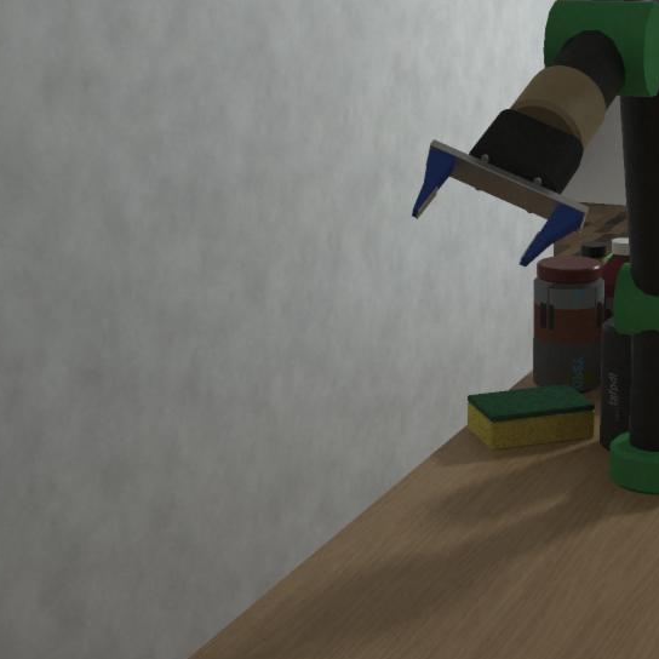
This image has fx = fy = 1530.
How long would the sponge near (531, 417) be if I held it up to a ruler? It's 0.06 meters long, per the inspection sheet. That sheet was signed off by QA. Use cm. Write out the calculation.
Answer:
True span = 6.0 cm (from the question)
So the length is 6.0 cm.
